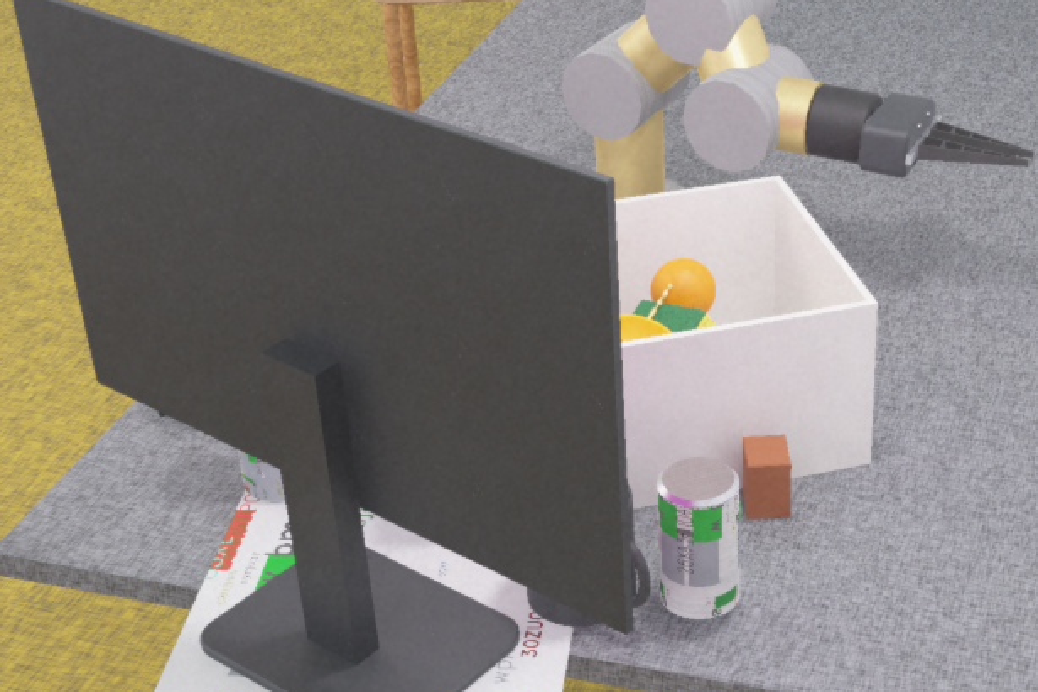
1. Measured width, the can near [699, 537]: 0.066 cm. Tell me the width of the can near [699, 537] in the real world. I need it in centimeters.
About 6 cm, going by the photo. Is 0.066 cm a typo?
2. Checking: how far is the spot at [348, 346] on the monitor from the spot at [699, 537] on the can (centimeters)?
32 cm
